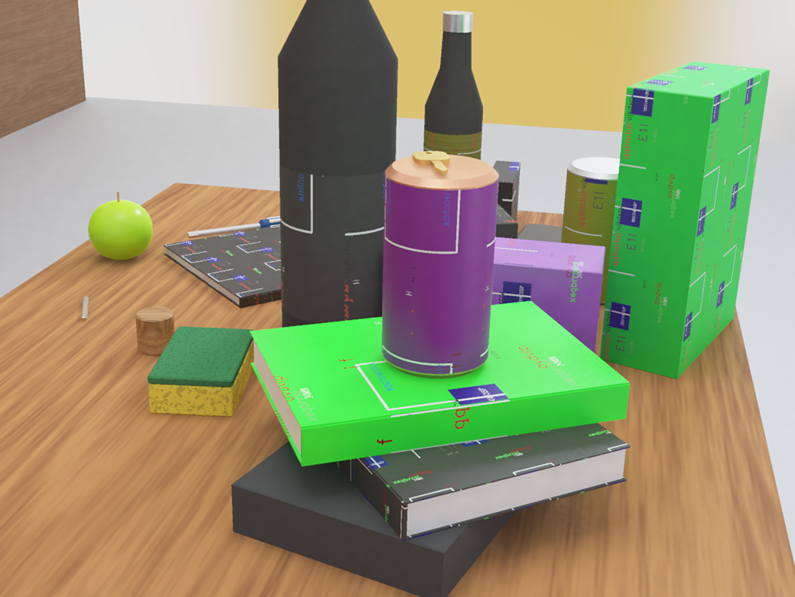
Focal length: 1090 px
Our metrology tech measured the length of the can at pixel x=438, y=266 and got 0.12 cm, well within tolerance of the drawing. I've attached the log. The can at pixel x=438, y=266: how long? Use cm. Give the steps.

0.12 cm can't be right, so I'll go by the picture.
Distance from the camera ≈ 62.4 cm
Opposite edges: (434, 378), (441, 175)
Span in pixels = sqrt((441 - 434)^2 + (378 - 175)^2) = 203 px
Actual span = distance from the camera * span in pixels / focal length = 62.4 * 203 / 1090 = 11.6 cm
